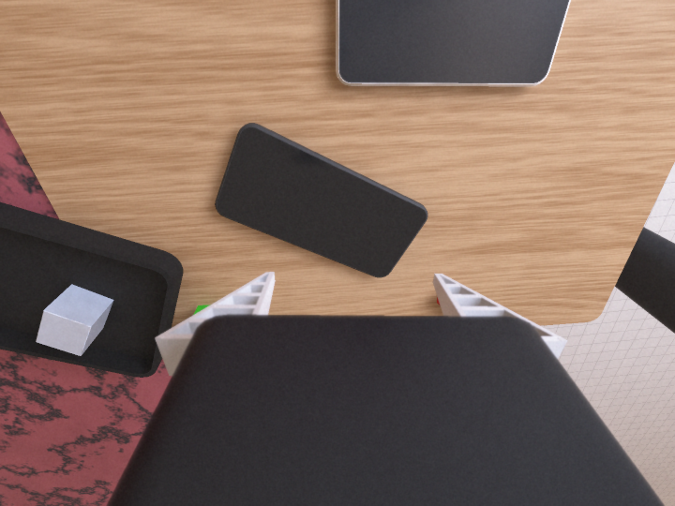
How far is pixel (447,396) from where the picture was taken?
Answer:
~2.7in
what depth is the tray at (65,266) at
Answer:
~11.1in
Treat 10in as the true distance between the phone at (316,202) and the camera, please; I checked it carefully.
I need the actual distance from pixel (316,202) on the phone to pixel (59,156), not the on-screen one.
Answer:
~7.4in
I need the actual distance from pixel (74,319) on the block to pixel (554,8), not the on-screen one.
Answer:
~16in
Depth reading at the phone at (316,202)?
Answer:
10in
